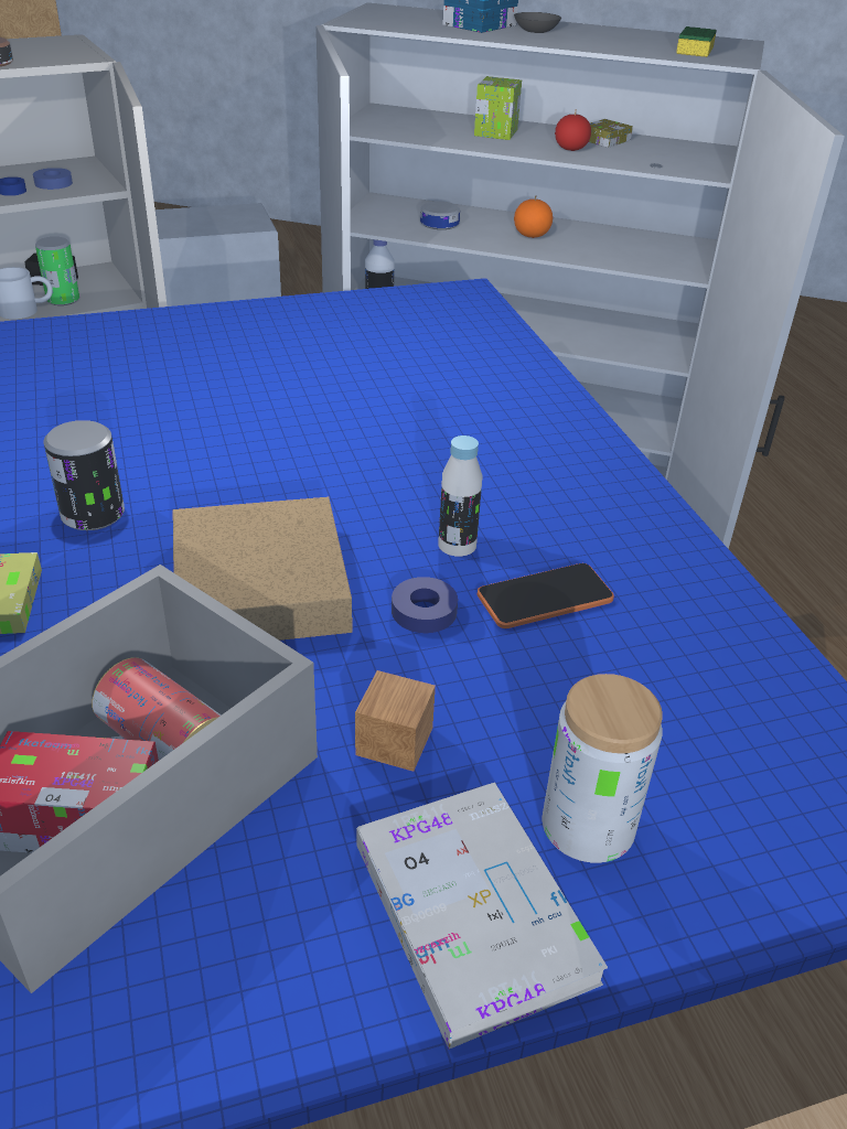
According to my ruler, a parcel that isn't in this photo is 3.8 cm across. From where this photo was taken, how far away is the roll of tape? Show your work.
Physical size: about 6.9 cm
Edge pixels: (392, 604), (457, 604)
Size in pixels = 457 - 392 = 65 px
Focal length: about 1010 px
Distance from the camera = focal length * physical size / size in pixels = 1010 * 6.9 / 65 = 107.2 cm
